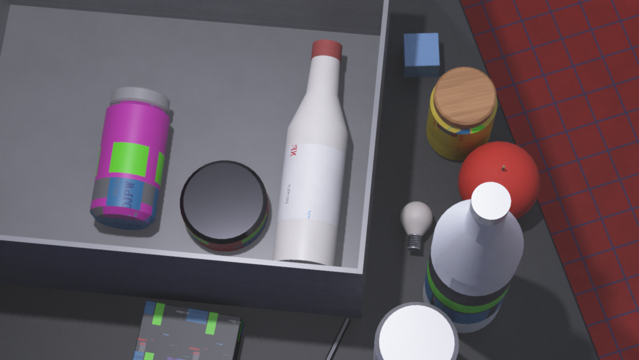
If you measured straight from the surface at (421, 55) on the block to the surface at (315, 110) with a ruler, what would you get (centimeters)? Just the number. 13
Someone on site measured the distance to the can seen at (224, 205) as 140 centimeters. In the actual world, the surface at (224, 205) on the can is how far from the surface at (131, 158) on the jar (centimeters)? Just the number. 10
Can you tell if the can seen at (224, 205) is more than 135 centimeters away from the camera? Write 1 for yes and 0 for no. 1
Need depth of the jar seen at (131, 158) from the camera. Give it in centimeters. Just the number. 139
